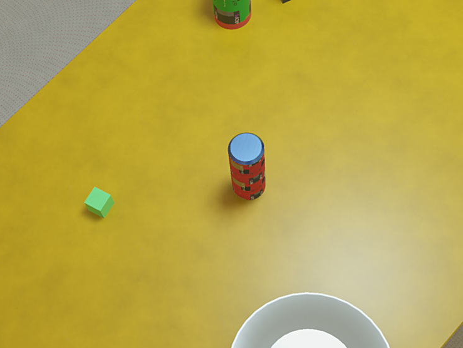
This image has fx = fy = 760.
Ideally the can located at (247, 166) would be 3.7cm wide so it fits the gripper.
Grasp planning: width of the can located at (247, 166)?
5.1cm

